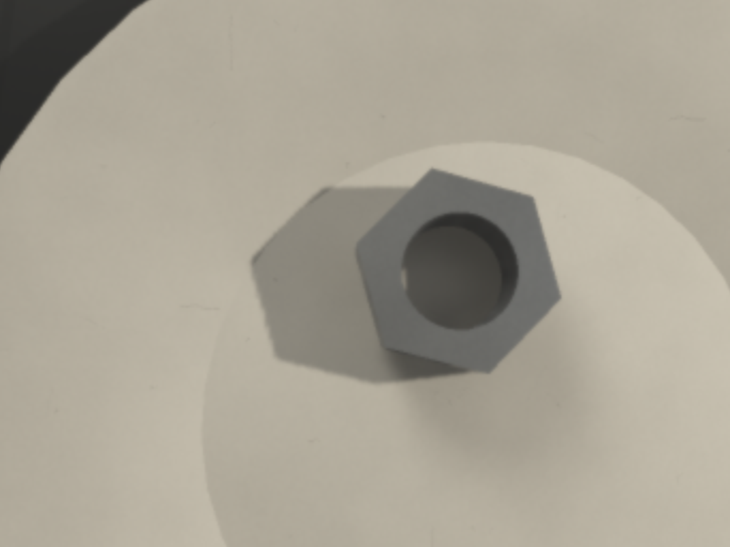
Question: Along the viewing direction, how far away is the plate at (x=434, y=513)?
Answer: 16.9 centimetres or so.

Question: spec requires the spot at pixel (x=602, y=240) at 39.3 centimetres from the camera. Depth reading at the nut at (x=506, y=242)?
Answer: The camera is 15.9 centimetres from the nut at (x=506, y=242).

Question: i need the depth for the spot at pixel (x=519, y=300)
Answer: I'd say 15.6 centimetres.

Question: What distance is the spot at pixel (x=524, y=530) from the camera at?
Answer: The spot at pixel (x=524, y=530) sits about 16.9 centimetres away.

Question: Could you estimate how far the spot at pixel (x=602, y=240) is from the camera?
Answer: 17.4 centimetres from the camera.

